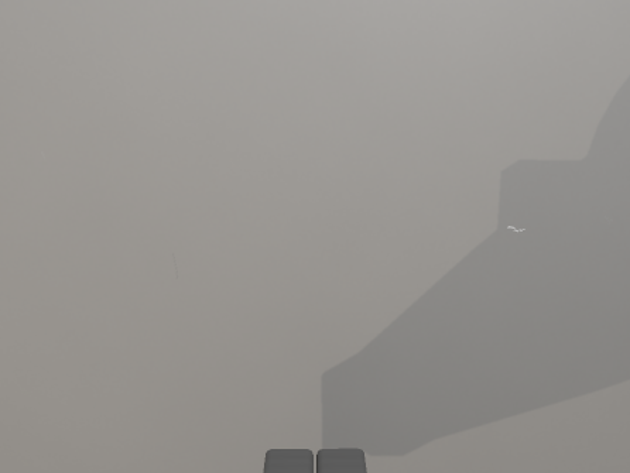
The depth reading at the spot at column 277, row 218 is 5 in.
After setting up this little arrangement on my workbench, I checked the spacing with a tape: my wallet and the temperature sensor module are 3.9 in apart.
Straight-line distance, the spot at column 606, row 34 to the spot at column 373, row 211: 2 in.
